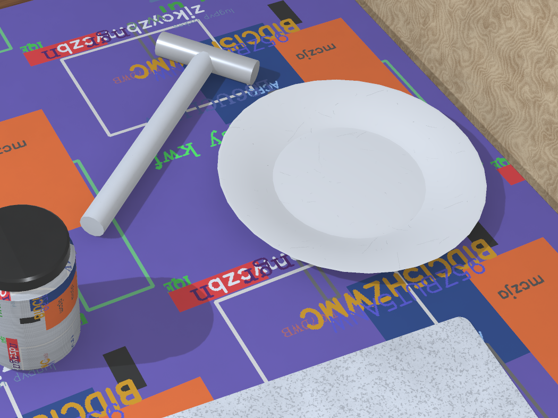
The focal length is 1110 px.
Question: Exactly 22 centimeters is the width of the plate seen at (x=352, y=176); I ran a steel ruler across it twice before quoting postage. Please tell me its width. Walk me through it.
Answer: Physical span ≈ 22.0 cm (from the question)
There's nothing to calculate: the width is 22.0 cm.
